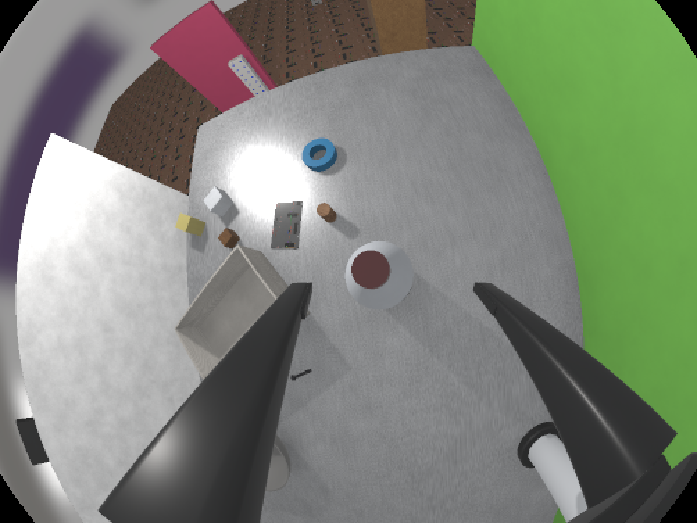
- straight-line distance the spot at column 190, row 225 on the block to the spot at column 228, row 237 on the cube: 106 millimeters
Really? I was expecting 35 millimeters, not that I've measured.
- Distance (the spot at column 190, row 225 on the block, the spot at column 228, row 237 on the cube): 106 millimeters
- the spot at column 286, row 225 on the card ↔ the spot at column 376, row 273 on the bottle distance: 276 millimeters
